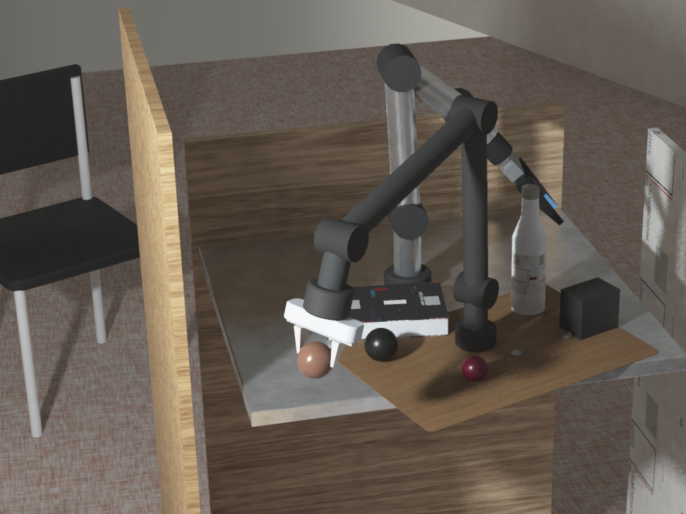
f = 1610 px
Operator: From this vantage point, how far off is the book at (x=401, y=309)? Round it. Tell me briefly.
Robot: The camera is separated from the book at (x=401, y=309) by 2.8 meters.
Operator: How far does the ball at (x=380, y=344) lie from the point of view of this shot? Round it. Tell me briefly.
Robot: The distance between the lens and the ball at (x=380, y=344) is 2.7 meters.
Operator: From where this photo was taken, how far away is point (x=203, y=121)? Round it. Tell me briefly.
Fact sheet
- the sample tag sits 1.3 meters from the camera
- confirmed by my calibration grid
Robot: The depth of point (x=203, y=121) is 6.5 meters.
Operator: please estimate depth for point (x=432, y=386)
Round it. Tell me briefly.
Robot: Point (x=432, y=386) is at a depth of 2.6 meters.
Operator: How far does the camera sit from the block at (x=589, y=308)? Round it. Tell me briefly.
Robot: The depth of the block at (x=589, y=308) is 2.7 meters.
